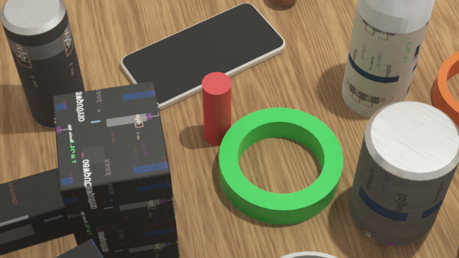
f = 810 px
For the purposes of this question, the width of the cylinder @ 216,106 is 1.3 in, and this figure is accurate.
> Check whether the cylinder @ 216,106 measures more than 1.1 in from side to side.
Yes
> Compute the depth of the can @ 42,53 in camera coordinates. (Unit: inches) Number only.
35.5
